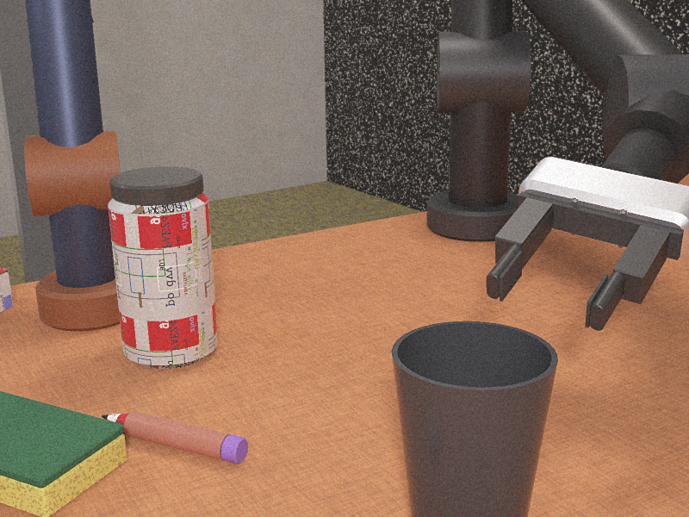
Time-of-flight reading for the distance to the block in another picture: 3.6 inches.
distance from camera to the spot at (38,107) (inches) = 29.3
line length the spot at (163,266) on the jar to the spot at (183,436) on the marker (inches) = 5.8
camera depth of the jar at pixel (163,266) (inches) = 26
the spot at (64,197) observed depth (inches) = 29.1
